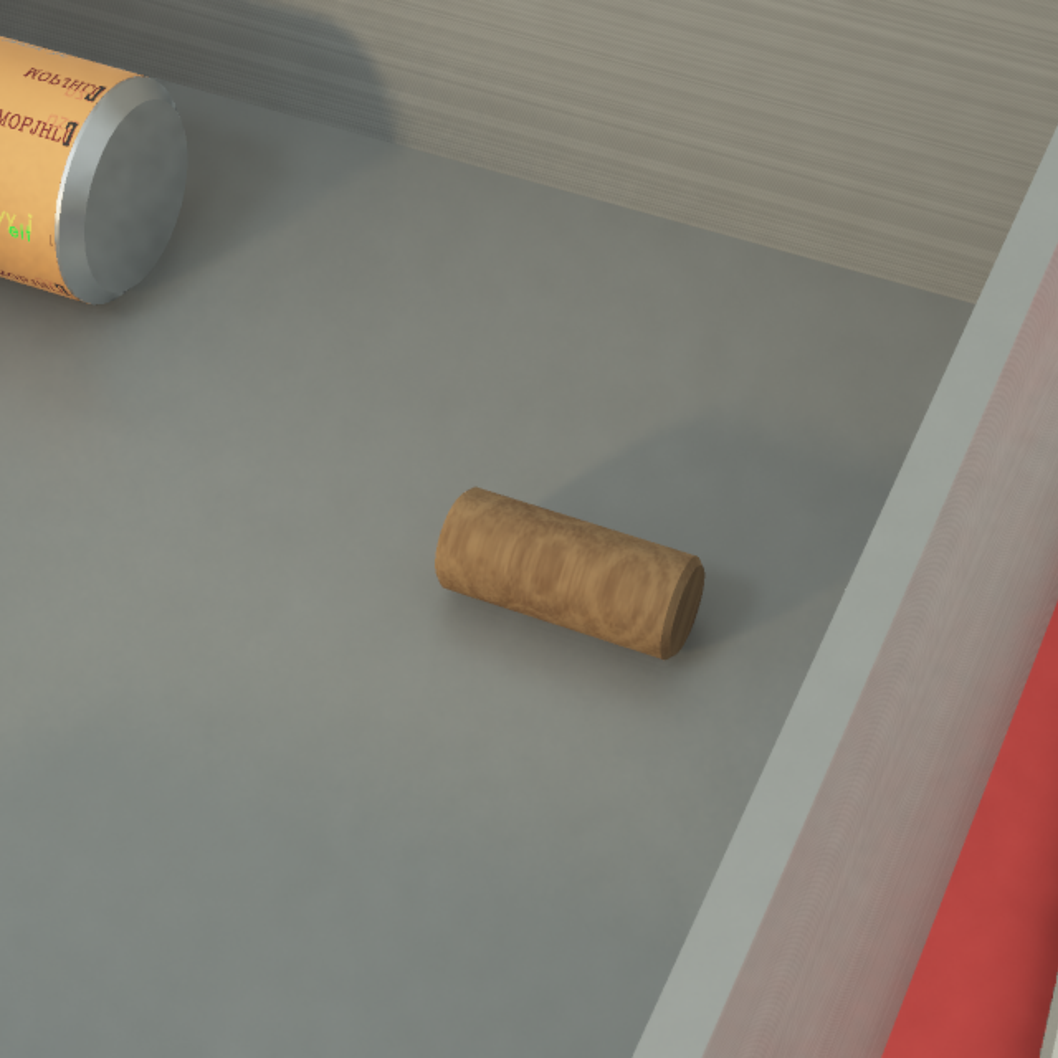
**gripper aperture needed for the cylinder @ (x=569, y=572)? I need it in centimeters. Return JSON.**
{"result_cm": 2.1}

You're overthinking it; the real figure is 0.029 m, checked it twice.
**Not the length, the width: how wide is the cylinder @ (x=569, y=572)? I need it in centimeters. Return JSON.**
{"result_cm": 2.9}

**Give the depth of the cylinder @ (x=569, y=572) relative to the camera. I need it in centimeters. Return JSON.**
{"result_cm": 67.9}

